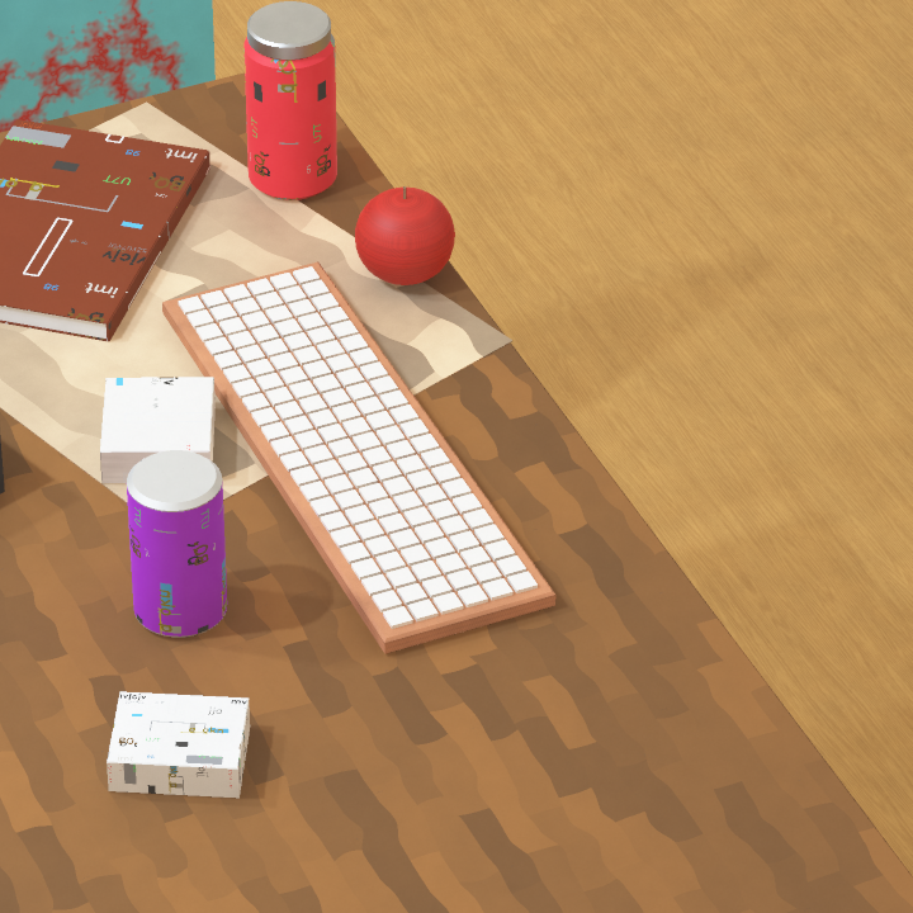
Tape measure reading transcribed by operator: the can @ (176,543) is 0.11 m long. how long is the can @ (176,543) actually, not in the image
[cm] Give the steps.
Actual size = 11.0 cm, as given
Answer: 11.0 cm
